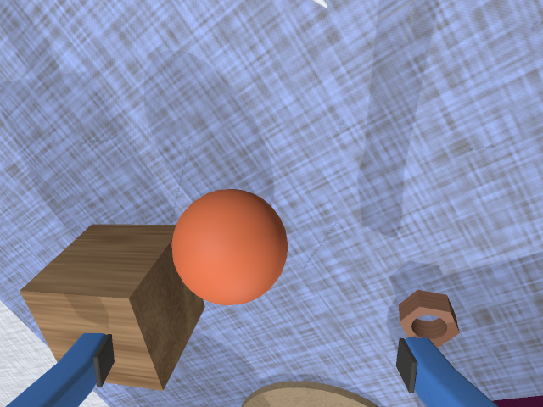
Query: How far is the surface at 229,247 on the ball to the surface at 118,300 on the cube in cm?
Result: 4.6cm.
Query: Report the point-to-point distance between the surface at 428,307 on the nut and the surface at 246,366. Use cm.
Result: 10.4cm.
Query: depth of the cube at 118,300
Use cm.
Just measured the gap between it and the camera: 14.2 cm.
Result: 14.2cm.
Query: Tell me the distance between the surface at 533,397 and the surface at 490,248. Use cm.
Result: 8cm.
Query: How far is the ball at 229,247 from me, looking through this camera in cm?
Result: 13.2cm.
